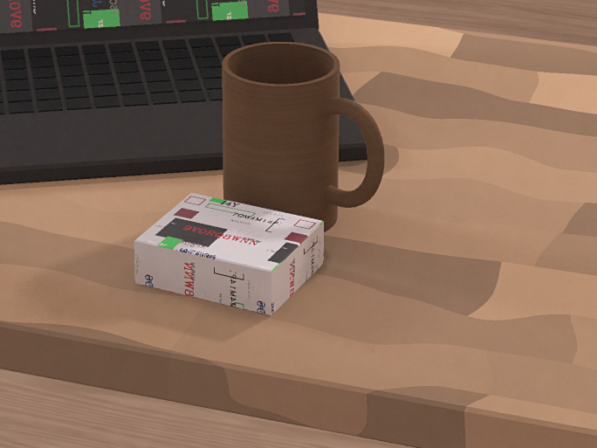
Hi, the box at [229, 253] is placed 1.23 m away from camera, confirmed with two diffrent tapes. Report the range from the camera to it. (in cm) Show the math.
Distance: about 123.0 cm, as given
There's nothing to calculate: the depth is 123.0 cm.
